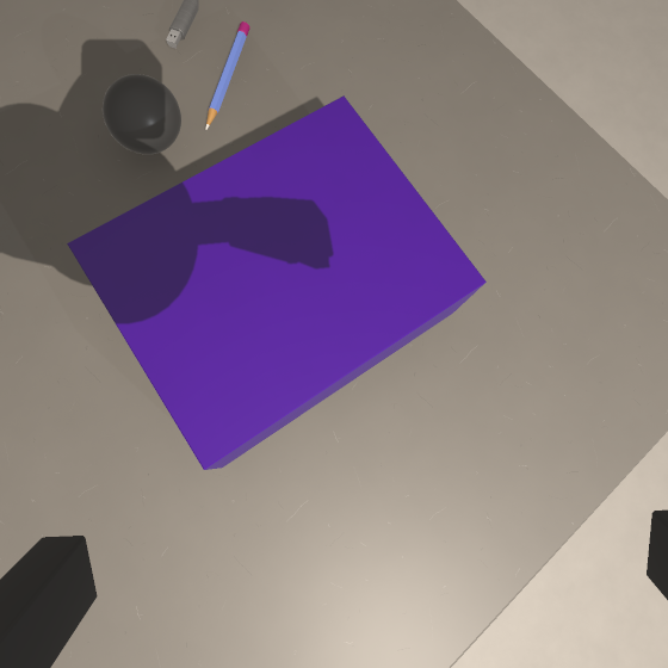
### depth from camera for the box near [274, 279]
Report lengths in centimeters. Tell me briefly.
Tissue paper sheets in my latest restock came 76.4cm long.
Depth: 31.2cm.

